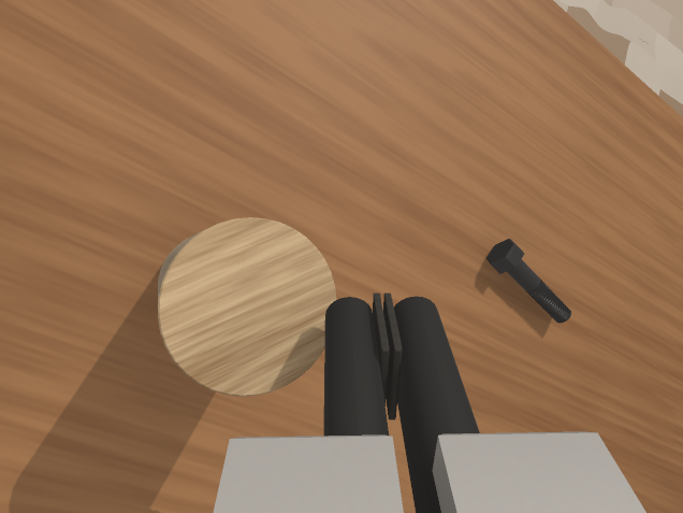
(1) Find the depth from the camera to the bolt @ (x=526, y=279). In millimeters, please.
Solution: 186
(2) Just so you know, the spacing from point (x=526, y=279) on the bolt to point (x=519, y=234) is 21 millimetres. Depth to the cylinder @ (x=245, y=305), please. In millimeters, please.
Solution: 89
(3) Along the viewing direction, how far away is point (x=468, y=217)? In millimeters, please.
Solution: 184
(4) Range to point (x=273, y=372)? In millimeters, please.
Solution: 91
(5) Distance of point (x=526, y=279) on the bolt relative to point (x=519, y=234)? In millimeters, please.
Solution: 21
